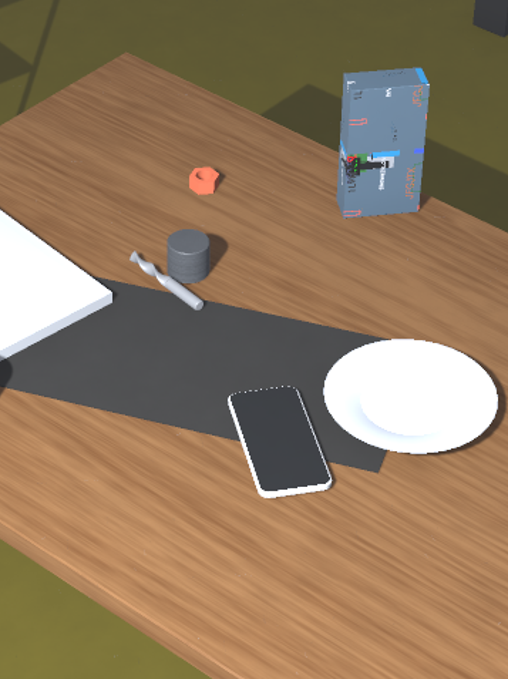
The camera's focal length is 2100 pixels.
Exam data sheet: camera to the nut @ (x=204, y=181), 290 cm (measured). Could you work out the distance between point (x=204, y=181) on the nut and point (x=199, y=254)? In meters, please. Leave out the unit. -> 0.2
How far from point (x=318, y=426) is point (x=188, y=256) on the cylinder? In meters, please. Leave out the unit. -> 0.33
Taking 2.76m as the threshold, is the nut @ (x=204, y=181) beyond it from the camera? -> Yes
